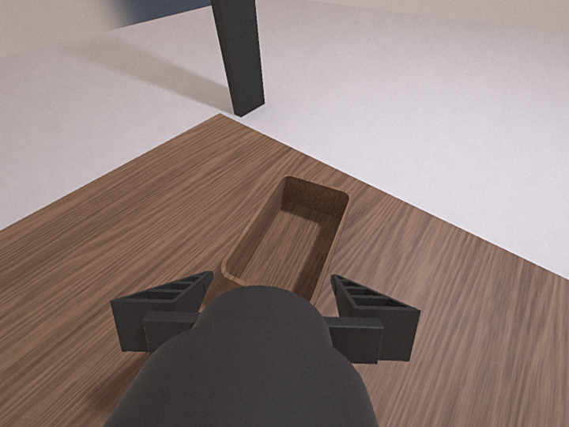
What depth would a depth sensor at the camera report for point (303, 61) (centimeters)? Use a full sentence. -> Along the camera's viewing axis, point (303, 61) is 227.6 cm out.
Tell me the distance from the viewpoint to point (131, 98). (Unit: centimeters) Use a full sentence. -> The z-distance from the camera to point (131, 98) is 187.4 cm.
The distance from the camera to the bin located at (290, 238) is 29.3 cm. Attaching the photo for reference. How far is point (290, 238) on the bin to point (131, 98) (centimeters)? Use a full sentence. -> The vector from point (290, 238) on the bin to point (131, 98) has a length of 226.5 cm.
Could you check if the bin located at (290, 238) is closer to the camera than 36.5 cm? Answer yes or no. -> Yes
